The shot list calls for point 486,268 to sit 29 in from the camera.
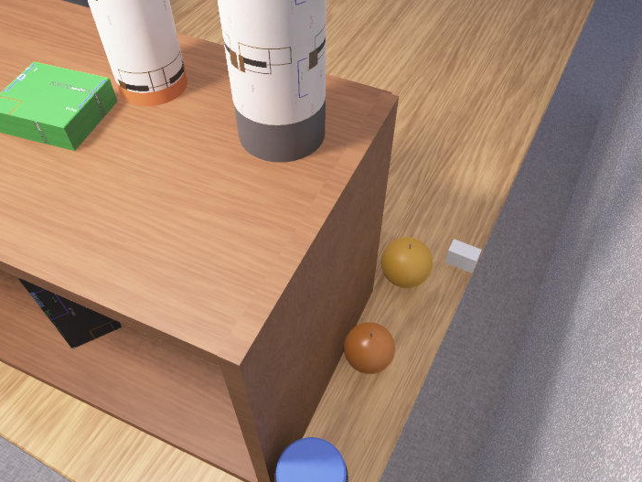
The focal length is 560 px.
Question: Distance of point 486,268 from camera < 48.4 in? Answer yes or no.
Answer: No

